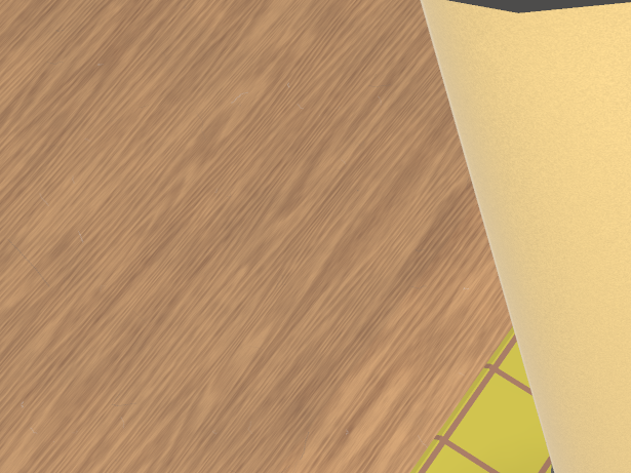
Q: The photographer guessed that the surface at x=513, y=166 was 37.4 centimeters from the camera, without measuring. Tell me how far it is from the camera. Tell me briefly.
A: It's roughly 39.4 centimeters from the lens.
